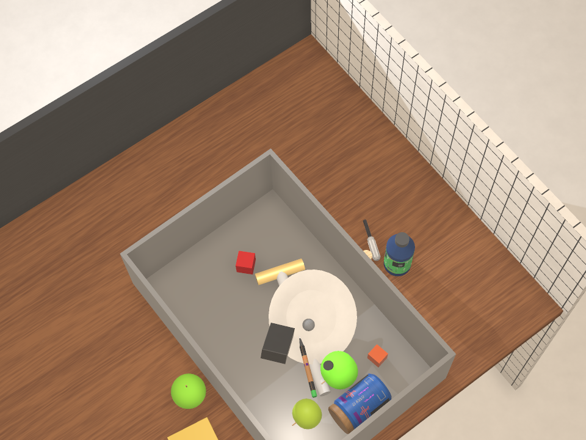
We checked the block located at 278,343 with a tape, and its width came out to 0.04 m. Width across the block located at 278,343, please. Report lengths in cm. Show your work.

True size = 4.0 cm, as given
Answer: 4.0 cm
